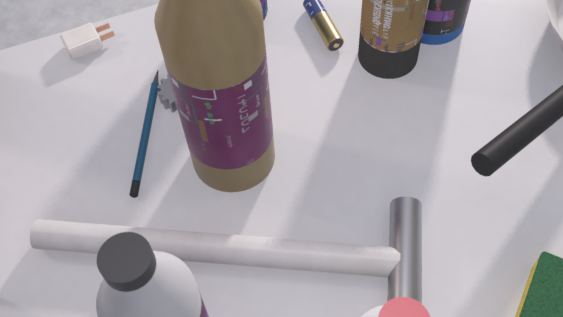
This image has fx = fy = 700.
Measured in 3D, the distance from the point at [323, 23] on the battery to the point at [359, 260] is 0.26 m.
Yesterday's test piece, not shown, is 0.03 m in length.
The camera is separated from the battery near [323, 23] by 0.71 m.
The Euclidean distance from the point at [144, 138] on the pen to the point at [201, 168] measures 0.08 m.
